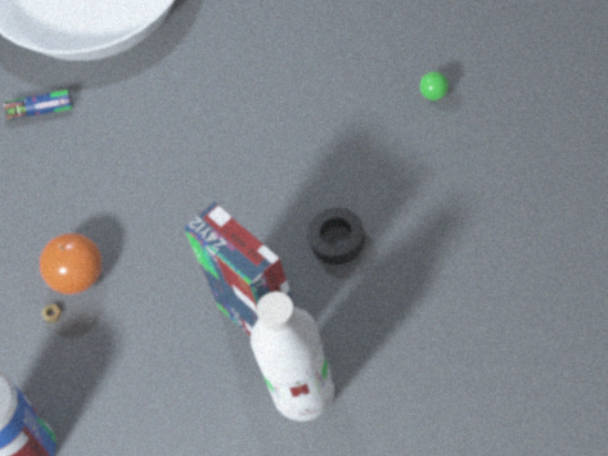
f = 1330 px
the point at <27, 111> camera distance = 144 cm
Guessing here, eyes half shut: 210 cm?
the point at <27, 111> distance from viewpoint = 144 cm
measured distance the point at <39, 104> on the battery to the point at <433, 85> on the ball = 42 cm
